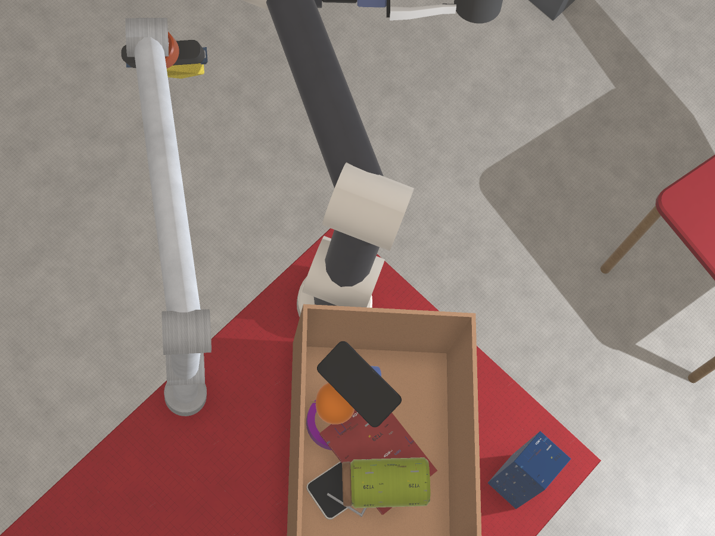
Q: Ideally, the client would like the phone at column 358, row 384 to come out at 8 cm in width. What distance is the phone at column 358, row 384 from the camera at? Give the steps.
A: True span ≈ 7.2 cm
Edge pixels: (344, 398), (373, 369)
Span in pixels = √((373 − 344)² + (398 − 369)²) = 41 px
Focal length ≈ 1190 px
Distance from the camera = focal length × true span / span in pixels = 1190 × 7.2 / 41 = 209.0 cm
